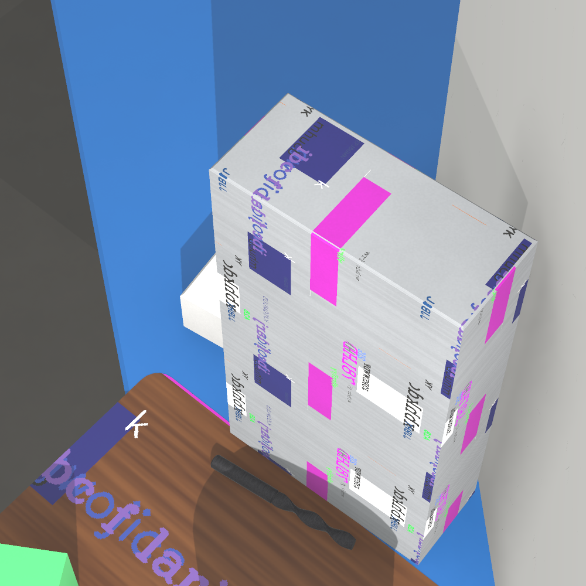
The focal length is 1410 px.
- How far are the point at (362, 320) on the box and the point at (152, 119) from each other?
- About 26.6cm, straight-line.
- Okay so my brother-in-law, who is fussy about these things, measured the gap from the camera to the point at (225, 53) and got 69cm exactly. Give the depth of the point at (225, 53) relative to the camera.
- I'll go with the given 69cm.
